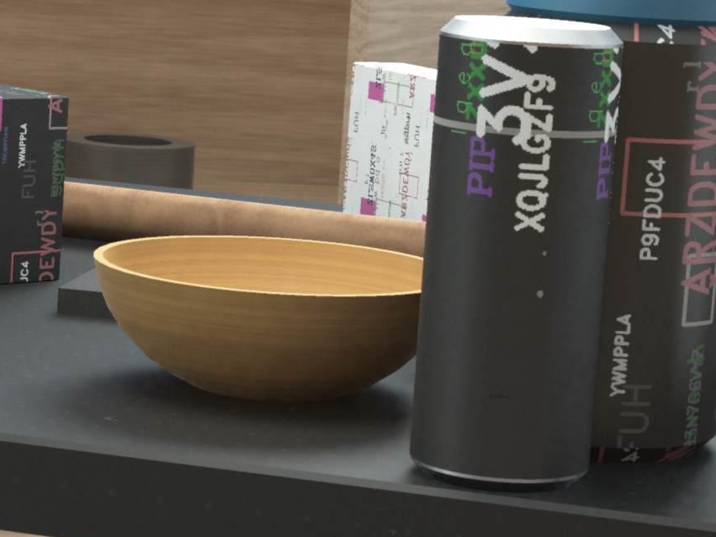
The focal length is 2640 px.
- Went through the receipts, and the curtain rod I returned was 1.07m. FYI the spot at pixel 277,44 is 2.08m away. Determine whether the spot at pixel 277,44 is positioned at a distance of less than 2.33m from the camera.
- yes
